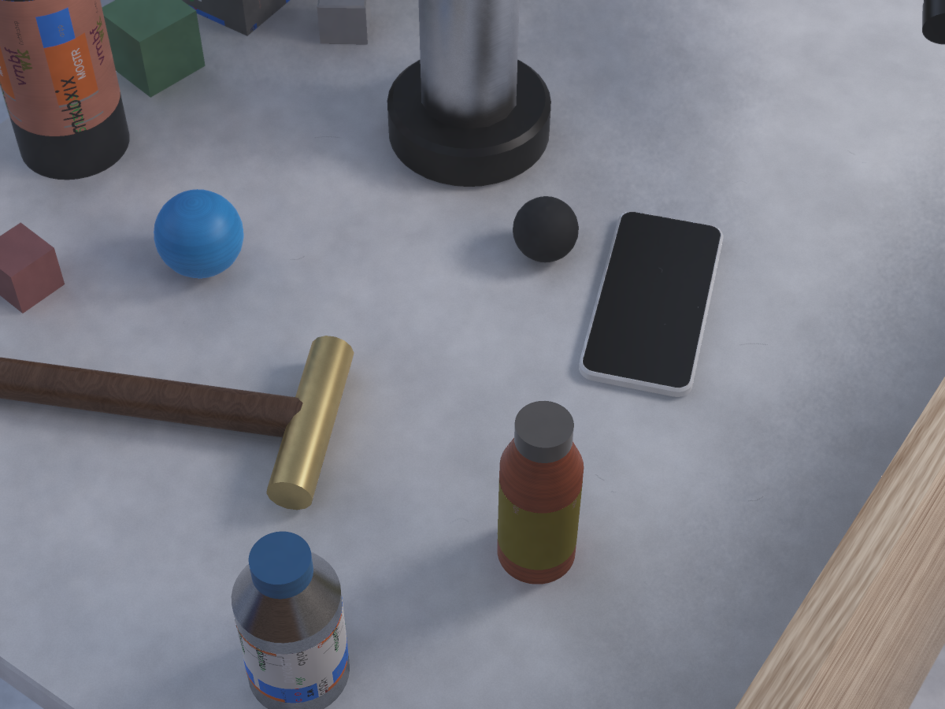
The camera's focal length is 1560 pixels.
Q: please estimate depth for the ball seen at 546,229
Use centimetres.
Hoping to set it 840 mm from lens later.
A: ~98.9 centimetres
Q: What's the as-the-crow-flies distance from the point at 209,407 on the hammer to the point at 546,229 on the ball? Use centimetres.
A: ~24.1 centimetres
